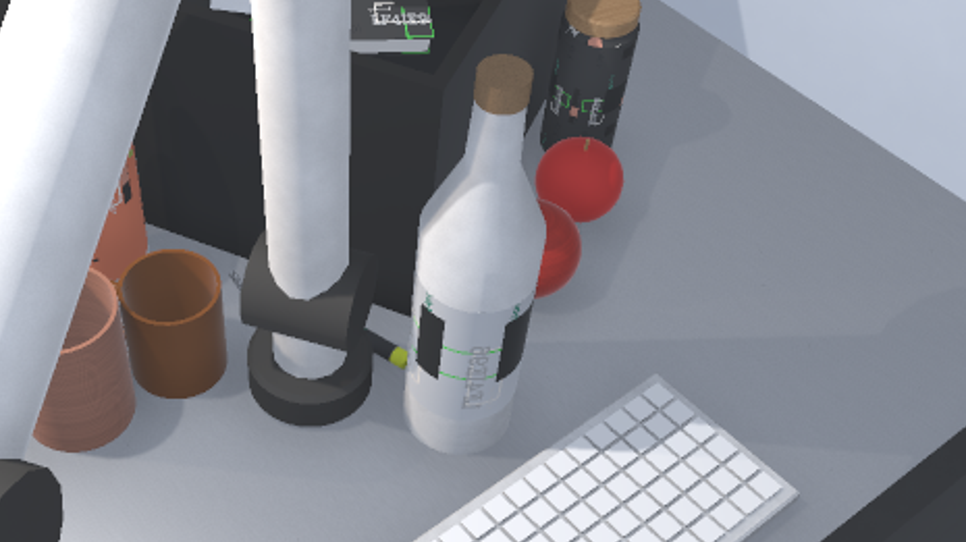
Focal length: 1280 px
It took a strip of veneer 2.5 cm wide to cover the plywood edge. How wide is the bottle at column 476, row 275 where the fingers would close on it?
7 cm
